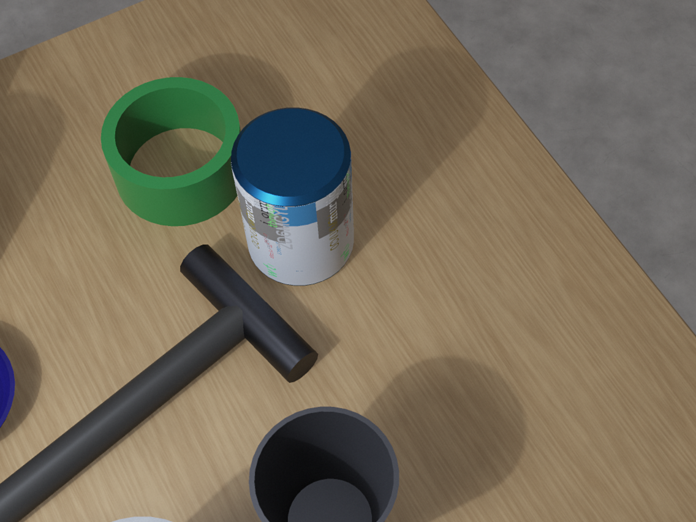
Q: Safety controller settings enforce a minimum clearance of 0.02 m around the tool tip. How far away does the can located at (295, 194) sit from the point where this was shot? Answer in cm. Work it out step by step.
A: Real size ≈ 7.1 cm
Opposite edges: (240, 207), (352, 185)
Apparent size = √((352 − 240)² + (207 − 185)²) = 114 px
Focal length ≈ 1090 px
Distance = focal length × real size / apparent size = 1090 × 7.1 / 114 = 67.9 cm
